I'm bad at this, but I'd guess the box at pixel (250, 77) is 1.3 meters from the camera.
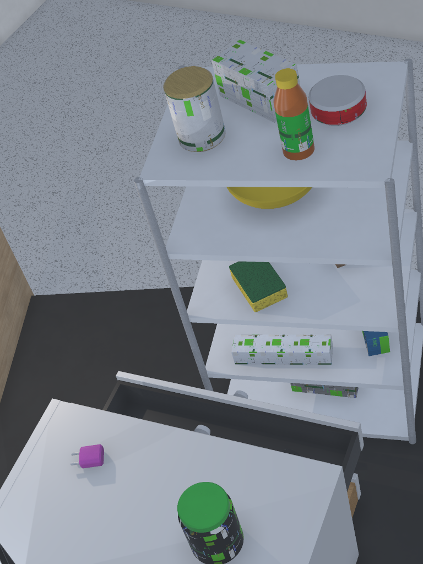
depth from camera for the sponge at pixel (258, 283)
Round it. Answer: around 1.7 meters
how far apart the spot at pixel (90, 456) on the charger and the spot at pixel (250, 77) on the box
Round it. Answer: around 0.7 meters
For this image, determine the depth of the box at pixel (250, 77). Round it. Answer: around 1.5 meters
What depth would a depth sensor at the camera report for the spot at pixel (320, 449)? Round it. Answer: around 1.8 meters
